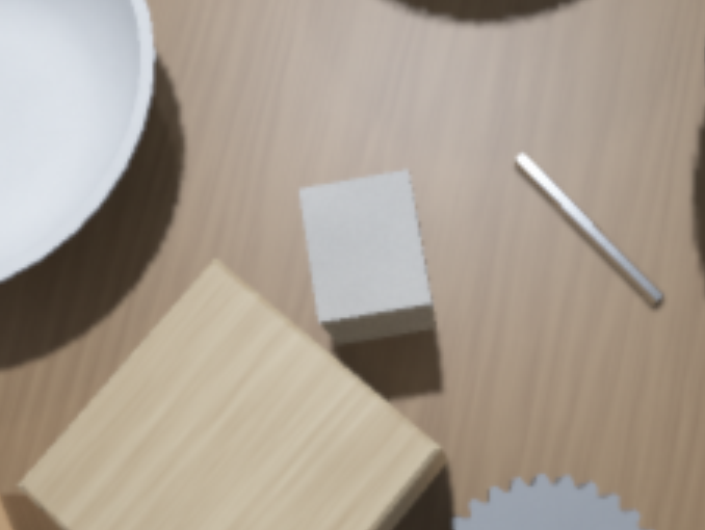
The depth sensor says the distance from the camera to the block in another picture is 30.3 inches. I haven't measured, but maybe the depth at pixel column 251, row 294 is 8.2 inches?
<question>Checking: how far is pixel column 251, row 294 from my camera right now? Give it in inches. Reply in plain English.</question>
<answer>Seen from the camera, pixel column 251, row 294 lies at a depth of 8.4 inches.</answer>
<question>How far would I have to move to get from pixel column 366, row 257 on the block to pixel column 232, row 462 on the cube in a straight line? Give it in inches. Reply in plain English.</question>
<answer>The distance from pixel column 366, row 257 on the block to pixel column 232, row 462 on the cube is 2.1 inches.</answer>
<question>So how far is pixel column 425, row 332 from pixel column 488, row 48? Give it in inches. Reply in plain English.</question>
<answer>The segment joining pixel column 425, row 332 and pixel column 488, row 48 has a length of 2.9 inches.</answer>
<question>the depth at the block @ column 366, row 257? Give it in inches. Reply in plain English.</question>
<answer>The block @ column 366, row 257 sits 9.3 inches from the camera.</answer>
